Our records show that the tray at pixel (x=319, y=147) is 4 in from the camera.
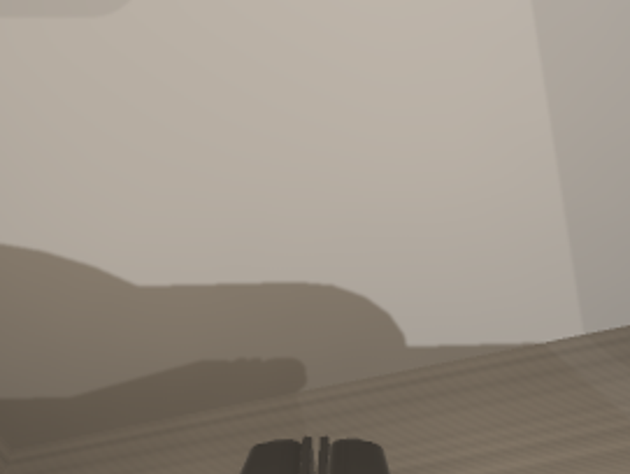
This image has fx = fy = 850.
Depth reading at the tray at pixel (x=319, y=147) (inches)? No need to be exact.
4 in.
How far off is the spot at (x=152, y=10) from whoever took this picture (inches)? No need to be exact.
Approx. 4 in.
